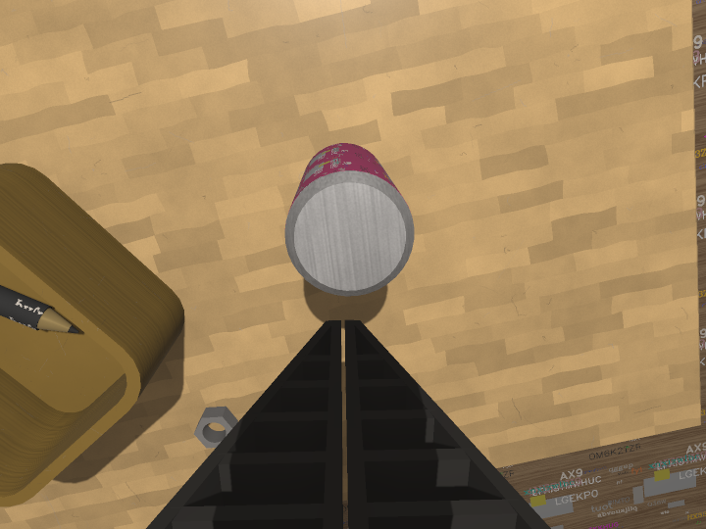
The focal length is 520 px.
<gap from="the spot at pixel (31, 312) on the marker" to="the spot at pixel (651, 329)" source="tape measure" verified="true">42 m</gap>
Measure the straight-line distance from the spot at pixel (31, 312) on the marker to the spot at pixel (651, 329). Roughly 42.5 cm. The 42 m figure must have the wrong number or unit.
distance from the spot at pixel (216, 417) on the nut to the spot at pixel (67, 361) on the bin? 11.1 cm
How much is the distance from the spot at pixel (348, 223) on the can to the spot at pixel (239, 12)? 17.5 cm
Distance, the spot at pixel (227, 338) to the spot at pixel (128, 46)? 19.6 cm
